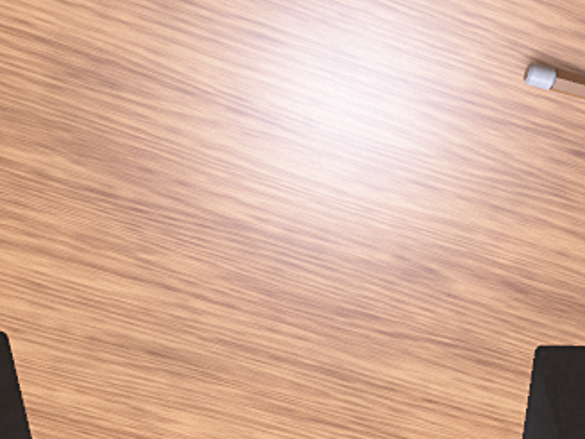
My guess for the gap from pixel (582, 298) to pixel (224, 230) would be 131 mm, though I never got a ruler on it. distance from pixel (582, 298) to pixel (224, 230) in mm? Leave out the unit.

152

